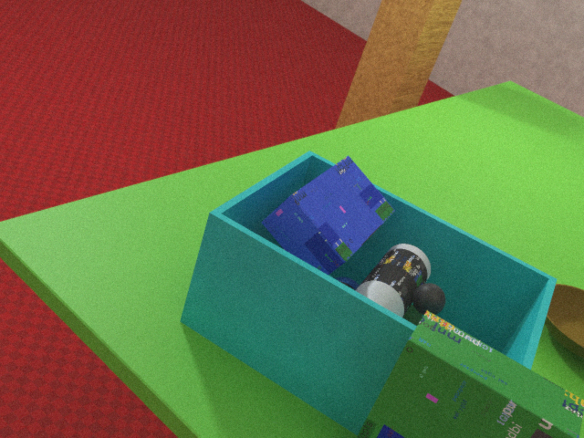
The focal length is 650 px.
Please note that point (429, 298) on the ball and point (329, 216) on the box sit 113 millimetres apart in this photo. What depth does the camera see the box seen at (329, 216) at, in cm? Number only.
57

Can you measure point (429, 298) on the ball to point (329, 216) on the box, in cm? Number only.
11.3

